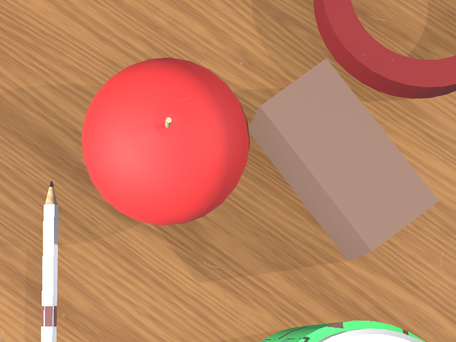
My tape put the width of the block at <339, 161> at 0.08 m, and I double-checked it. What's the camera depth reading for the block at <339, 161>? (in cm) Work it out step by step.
Actual size ≈ 8.0 cm (your figure)
Opposite edges: (284, 88), (395, 233)
Size in pixels = √((395 - 284)² + (233 - 88)²) = 183 px
Focal length ≈ 1030 px
Depth = focal length × actual size / size in pixels = 1030 × 8.0 / 183 = 45.0 cm
